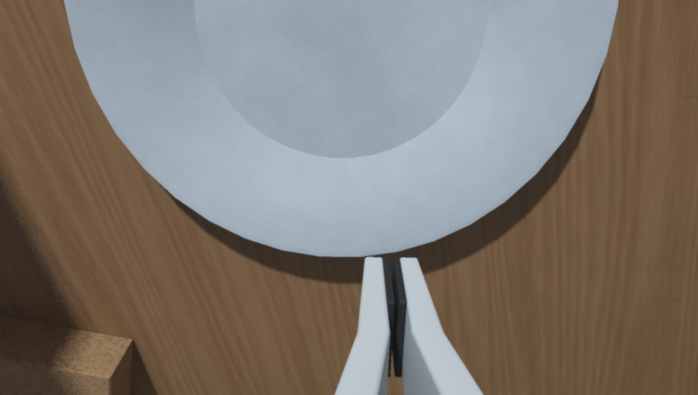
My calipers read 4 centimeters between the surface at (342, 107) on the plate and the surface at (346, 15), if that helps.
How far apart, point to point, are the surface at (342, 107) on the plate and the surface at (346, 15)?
The segment joining the surface at (342, 107) on the plate and the surface at (346, 15) has a length of 4 centimeters.
